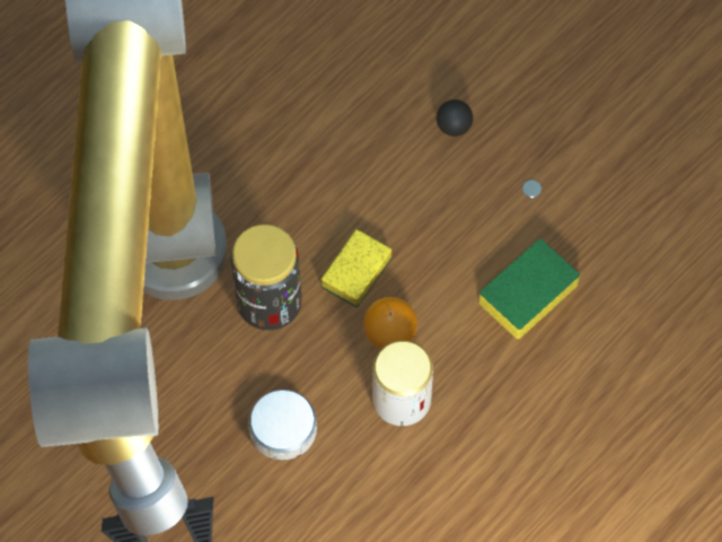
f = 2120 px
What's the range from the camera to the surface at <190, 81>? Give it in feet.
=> 9.5
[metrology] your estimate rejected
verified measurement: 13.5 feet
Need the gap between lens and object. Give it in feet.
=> 13.5
